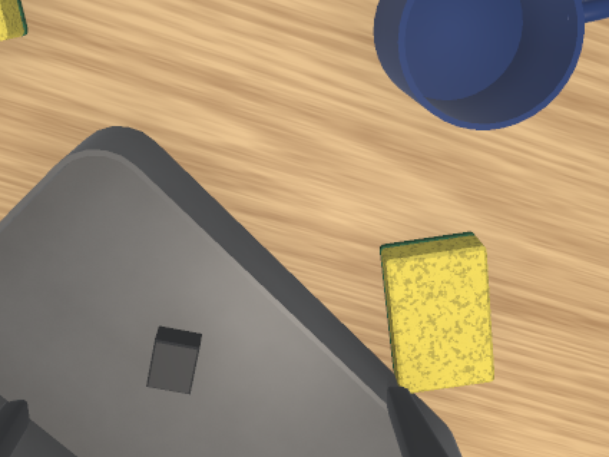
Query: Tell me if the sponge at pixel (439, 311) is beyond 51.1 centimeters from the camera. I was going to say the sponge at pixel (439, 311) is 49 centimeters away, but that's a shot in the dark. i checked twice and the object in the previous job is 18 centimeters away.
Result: No.
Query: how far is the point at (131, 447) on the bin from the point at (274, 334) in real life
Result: 12.1 centimeters.
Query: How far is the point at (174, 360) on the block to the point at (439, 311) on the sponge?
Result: 15.5 centimeters.
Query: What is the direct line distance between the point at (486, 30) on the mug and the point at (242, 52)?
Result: 13.1 centimeters.
